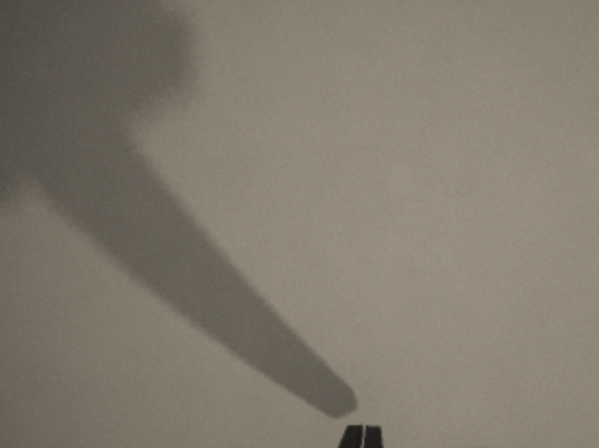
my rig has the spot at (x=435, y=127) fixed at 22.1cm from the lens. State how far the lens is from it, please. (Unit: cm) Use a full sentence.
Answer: The depth of the spot at (x=435, y=127) is 22.1 centimeters.
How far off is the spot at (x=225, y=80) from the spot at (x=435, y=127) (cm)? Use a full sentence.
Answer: A string stretched from the spot at (x=435, y=127) to the spot at (x=225, y=80) would measure 10.9 centimeters.
